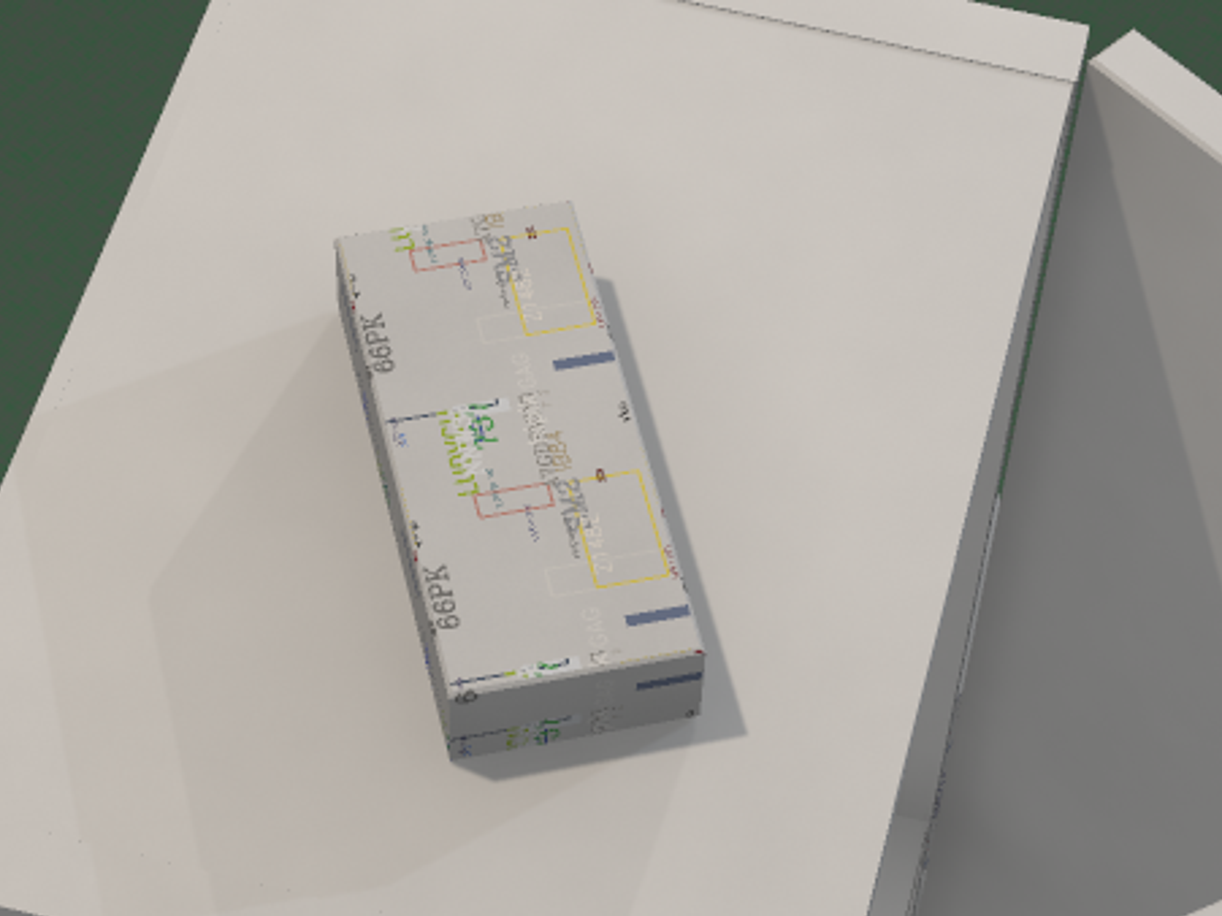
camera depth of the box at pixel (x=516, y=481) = 673 mm
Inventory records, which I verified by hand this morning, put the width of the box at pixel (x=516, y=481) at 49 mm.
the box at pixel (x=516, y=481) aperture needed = 49 mm
